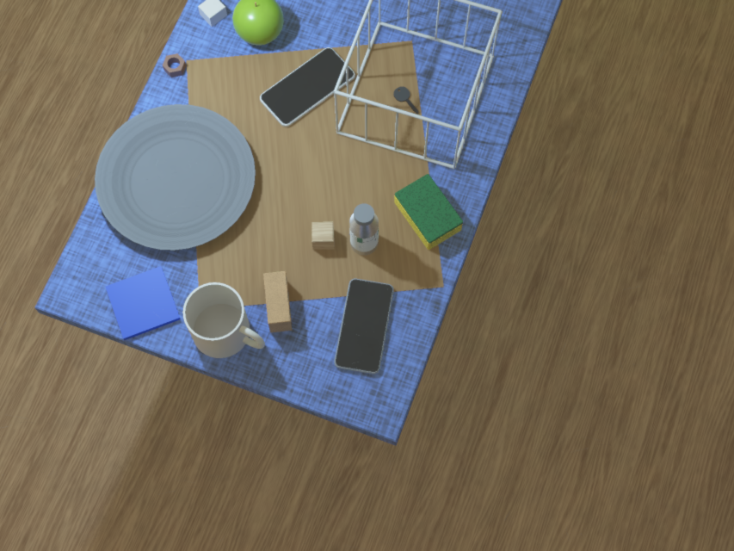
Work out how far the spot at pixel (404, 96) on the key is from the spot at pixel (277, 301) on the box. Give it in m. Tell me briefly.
My estimate is 0.41m.
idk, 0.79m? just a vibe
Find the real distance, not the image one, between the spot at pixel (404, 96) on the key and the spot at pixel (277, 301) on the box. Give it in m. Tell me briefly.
Straight line: 0.41m.
